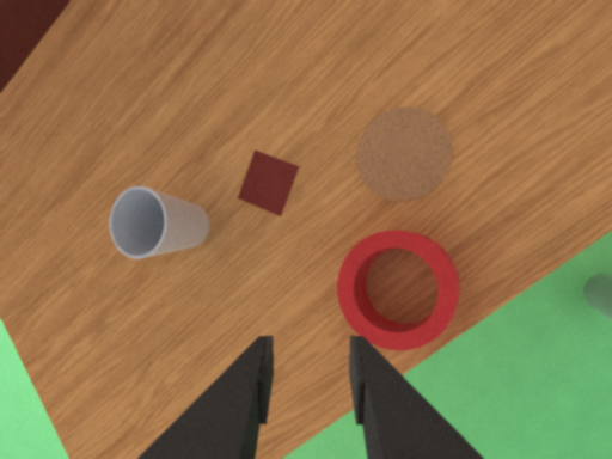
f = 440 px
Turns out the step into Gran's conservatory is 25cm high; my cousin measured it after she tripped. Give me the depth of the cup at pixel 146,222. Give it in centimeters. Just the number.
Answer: 50.7
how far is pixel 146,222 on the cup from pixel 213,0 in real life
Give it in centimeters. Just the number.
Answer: 28
